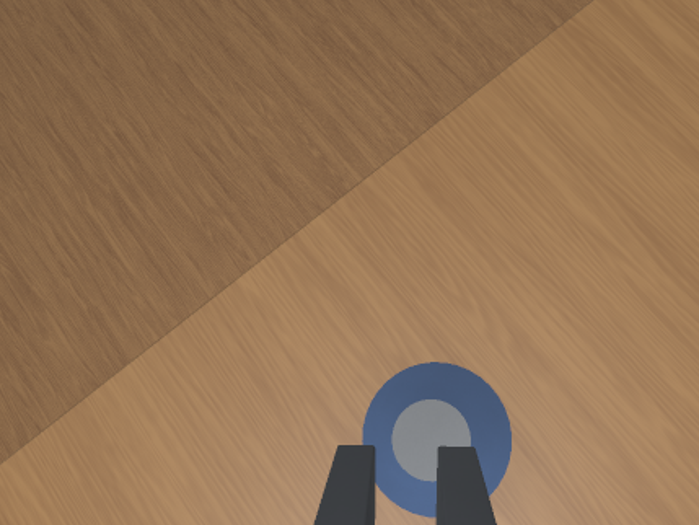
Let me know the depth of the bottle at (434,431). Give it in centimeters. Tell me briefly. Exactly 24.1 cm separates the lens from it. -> The answer is 24.1 cm.
